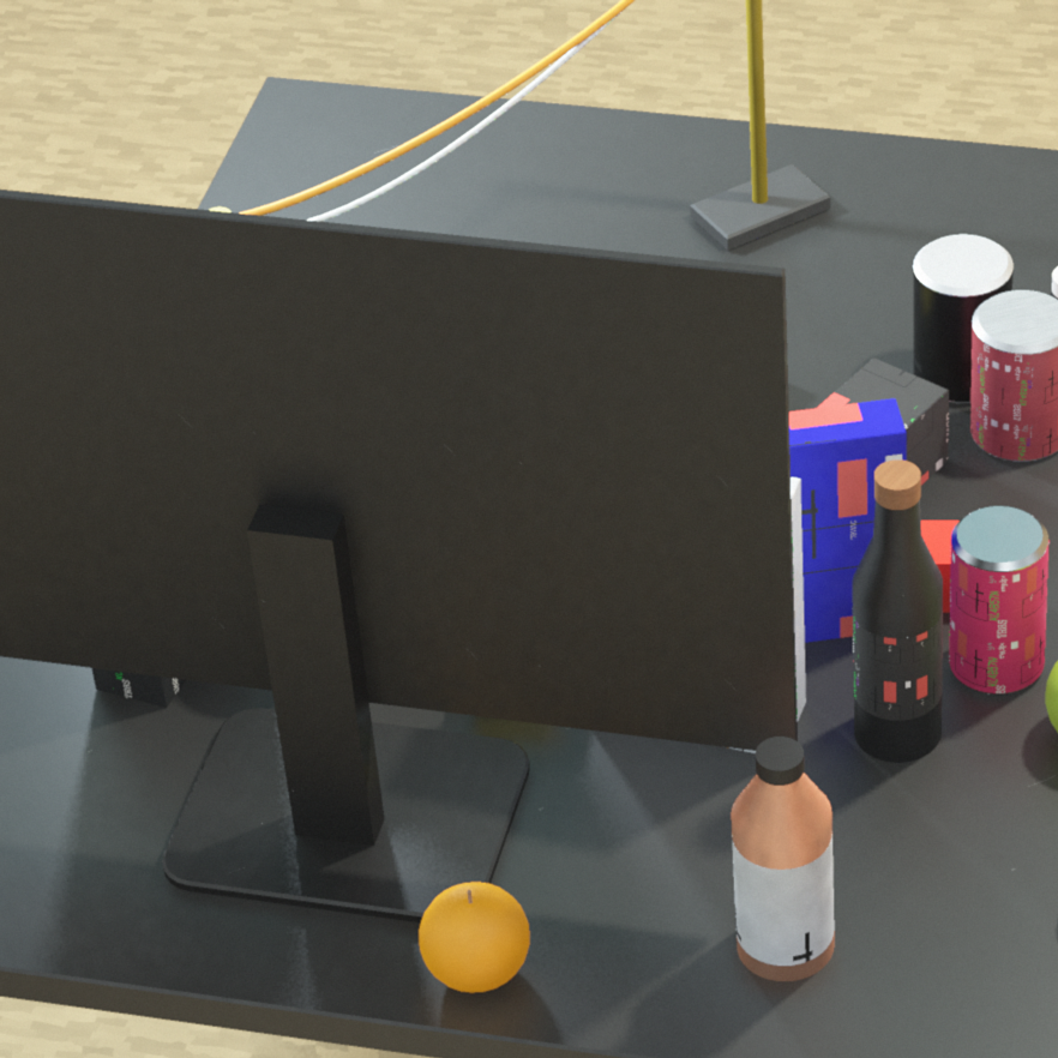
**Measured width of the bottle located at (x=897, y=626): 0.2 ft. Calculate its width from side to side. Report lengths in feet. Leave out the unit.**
0.2

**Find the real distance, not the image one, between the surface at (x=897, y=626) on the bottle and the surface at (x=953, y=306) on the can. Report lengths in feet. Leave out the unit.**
1.3

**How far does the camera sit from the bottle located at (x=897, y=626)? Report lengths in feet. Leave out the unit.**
8.2

